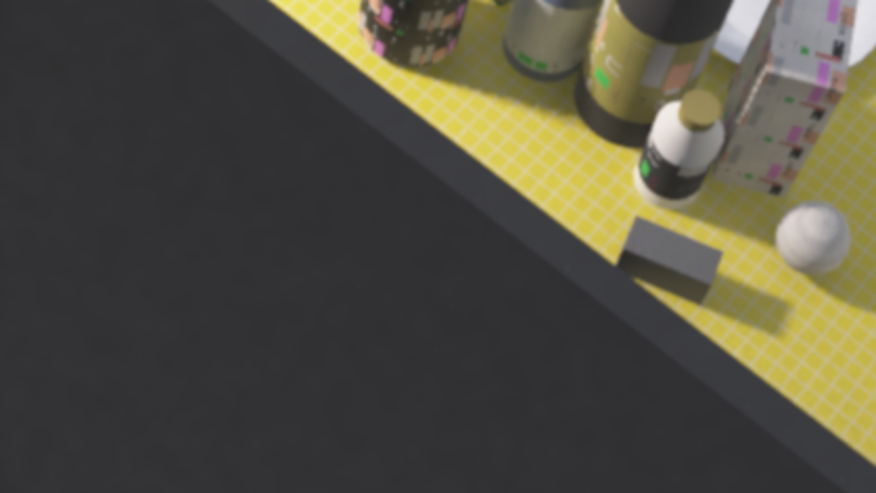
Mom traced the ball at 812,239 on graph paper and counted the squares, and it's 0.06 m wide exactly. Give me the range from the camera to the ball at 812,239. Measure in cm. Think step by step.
Actual size: about 6.0 cm, as given
Opposite edges: (776, 238), (849, 238)
Size in the image = 849 - 776 = 73 px
Focal length: about 2210 px
Distance from the camera = focal length * actual size / size in the image = 2210 * 6.0 / 73 = 181.6 cm
